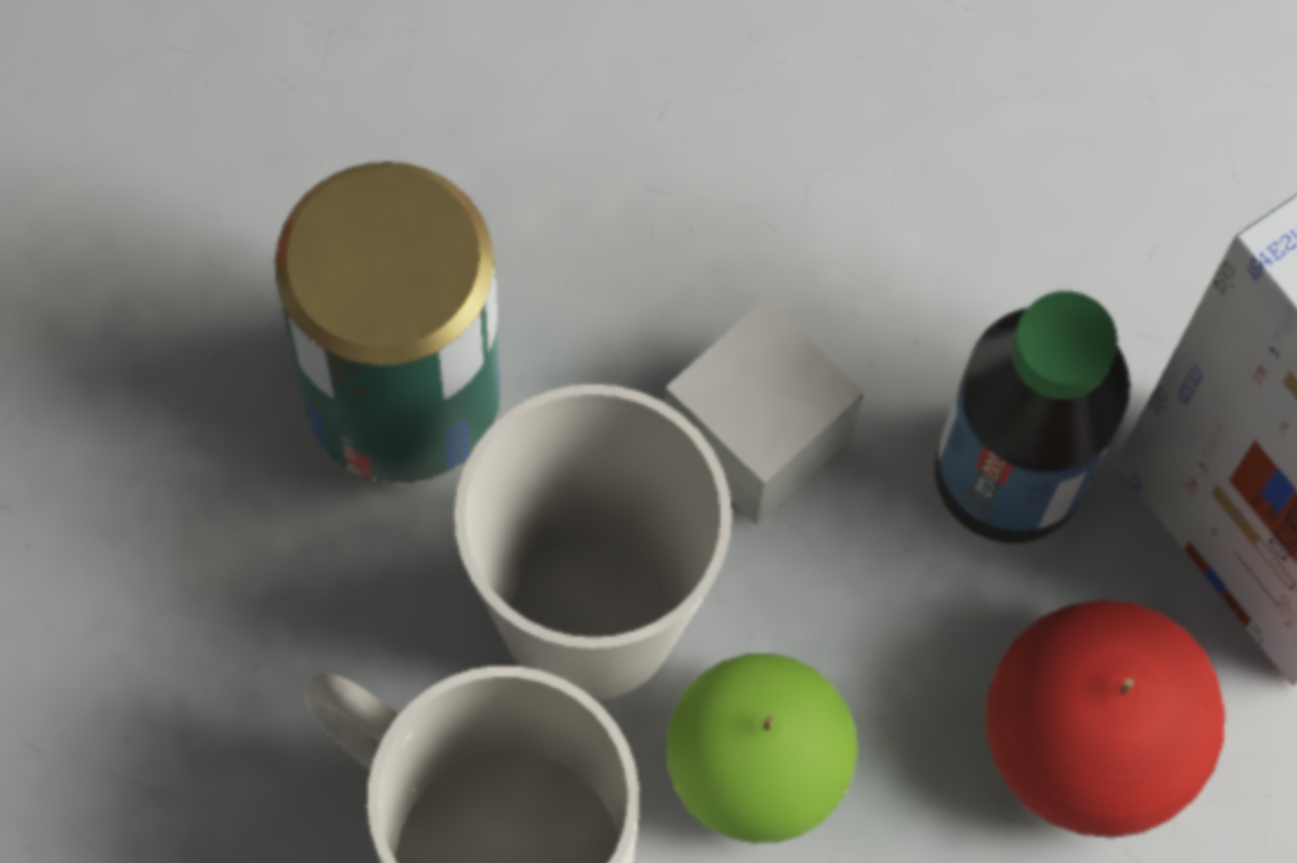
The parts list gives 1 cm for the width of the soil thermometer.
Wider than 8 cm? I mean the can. Nope
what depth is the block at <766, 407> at Around 100.5 cm
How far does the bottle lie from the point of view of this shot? Around 94.6 cm
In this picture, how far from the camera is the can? Around 92.9 cm
